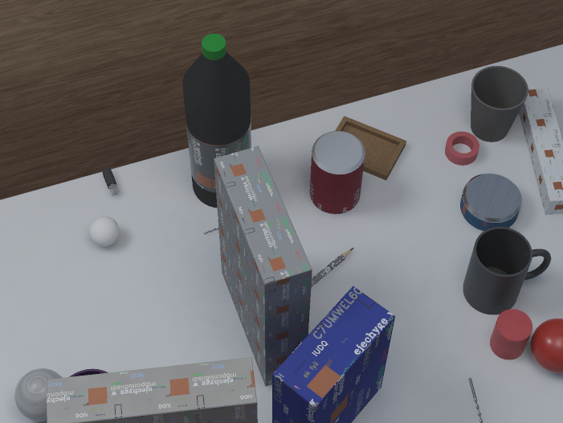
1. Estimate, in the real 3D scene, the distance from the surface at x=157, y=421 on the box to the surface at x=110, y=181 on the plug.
21.7 inches
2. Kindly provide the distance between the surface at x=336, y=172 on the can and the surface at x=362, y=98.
19.3 inches
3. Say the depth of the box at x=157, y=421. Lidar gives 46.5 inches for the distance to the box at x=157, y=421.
46.5 inches
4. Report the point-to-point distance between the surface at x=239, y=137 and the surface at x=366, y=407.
15.5 inches
